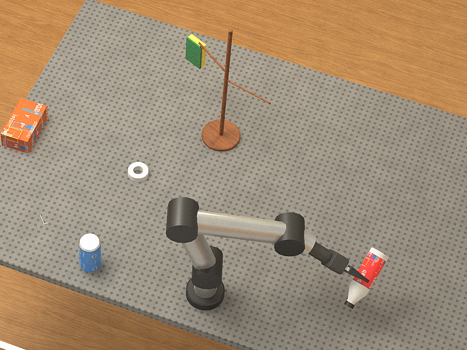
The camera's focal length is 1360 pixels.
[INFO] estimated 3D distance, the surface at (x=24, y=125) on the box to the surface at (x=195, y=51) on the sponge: 2 ft
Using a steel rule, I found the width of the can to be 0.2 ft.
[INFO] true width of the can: 0.2 ft
